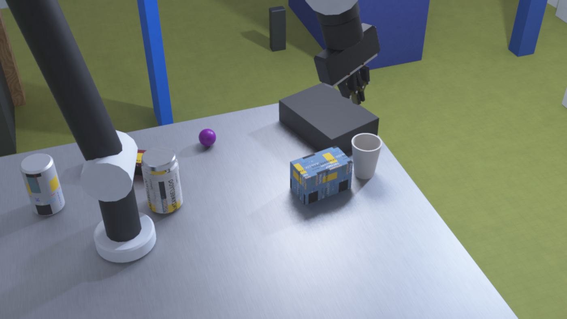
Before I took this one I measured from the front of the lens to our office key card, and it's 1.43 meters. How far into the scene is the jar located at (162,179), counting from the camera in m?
Close to 1.35 meters.
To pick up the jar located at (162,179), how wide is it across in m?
It's about 0.07 meters across.
